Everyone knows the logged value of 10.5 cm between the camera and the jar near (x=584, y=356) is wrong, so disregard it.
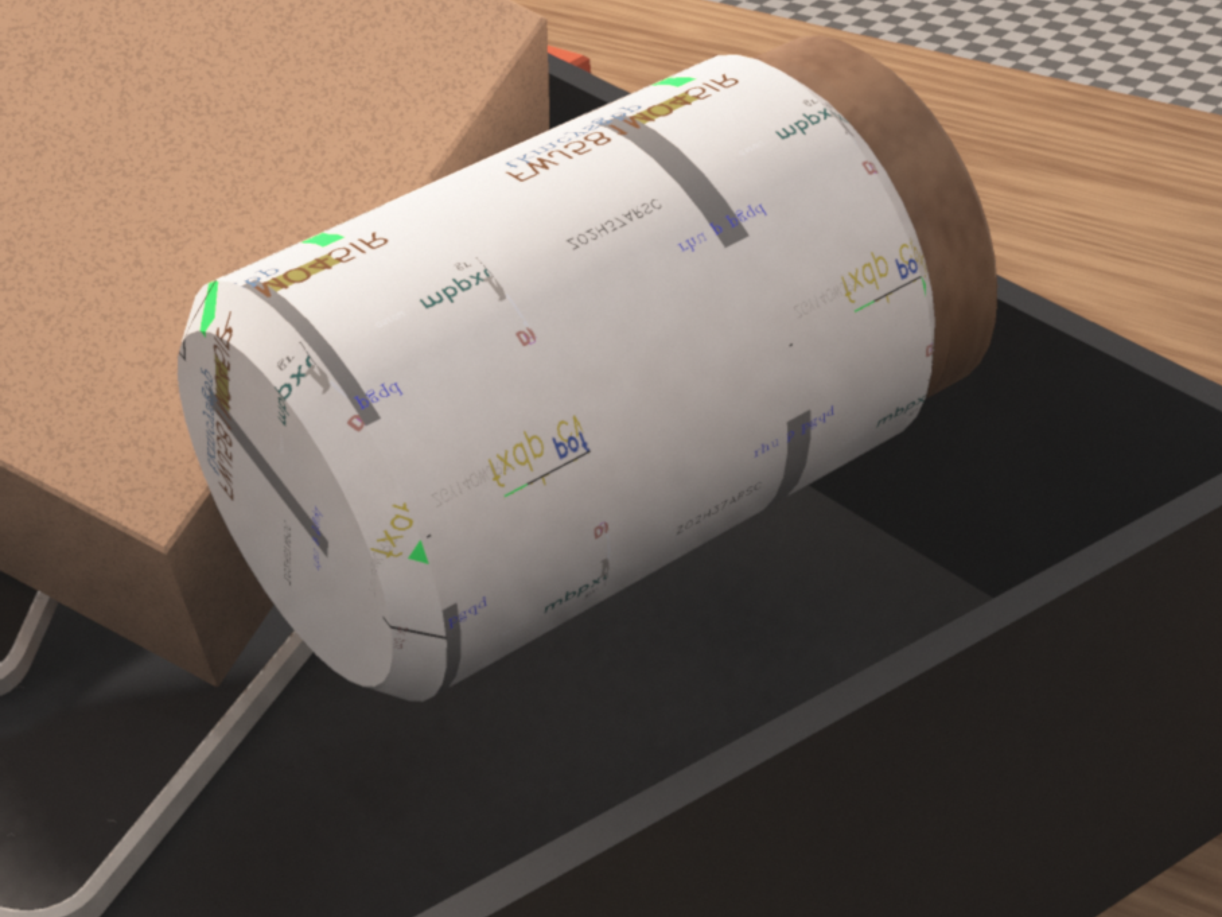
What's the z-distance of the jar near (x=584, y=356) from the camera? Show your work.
Actual size: about 14.0 cm
Endpoints: (231, 530), (977, 194)
Size in pixels = sqrt((977 - 231)^2 + (530 - 194)^2) = 818 px
Focal length: about 2580 px
Distance from the camera = focal length * actual size / size in pixels = 2580 * 14.0 / 818 = 44.2 cm
